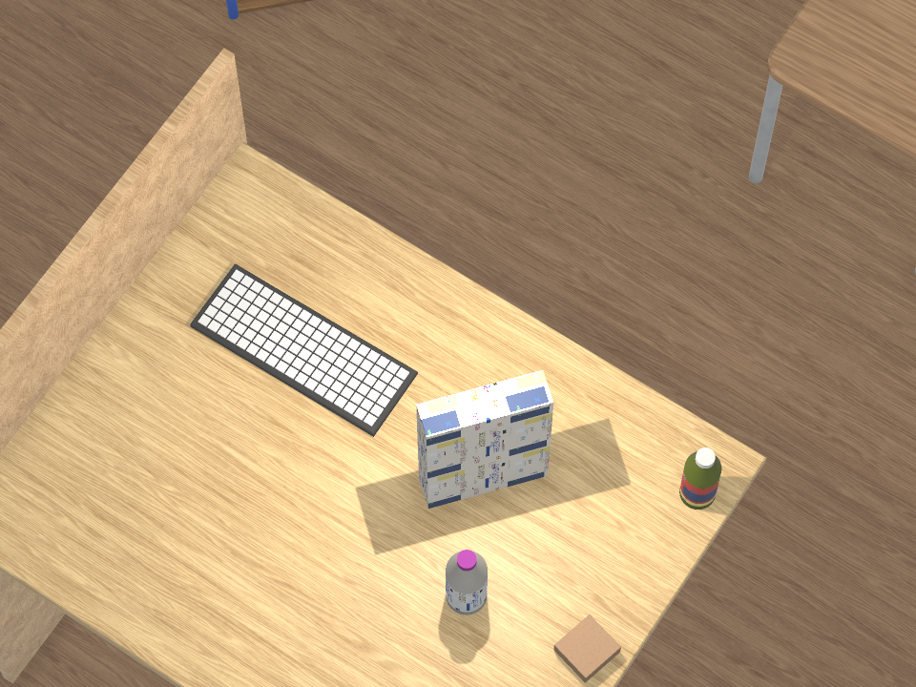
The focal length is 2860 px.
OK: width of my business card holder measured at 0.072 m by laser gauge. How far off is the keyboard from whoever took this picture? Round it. Estimated at 4.6 m.
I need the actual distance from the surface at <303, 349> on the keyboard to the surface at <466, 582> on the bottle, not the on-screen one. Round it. It comes to 0.5 m.
